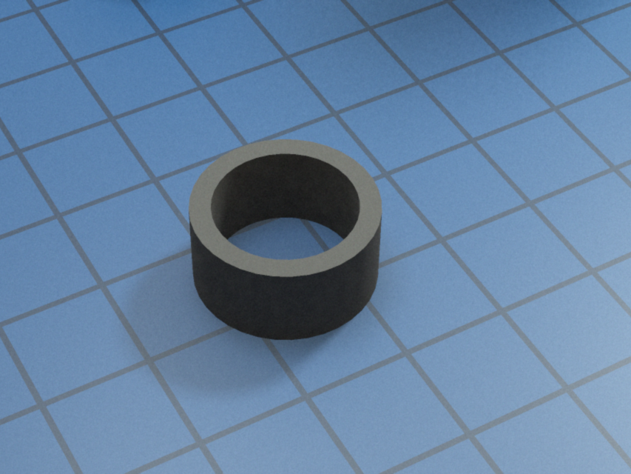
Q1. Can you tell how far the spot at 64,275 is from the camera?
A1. Its depth is about 32.5 in.

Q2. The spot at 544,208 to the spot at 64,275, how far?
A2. Somewhere around 10.4 in.

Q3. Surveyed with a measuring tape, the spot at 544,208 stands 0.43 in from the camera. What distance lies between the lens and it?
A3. 0.43 in can't be right. It looks like about 34 in.

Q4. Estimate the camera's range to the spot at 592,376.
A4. Depth: 30.8 in.

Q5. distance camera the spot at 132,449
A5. About 29.5 in from the camera.

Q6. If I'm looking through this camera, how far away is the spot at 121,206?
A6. About 33.9 in.

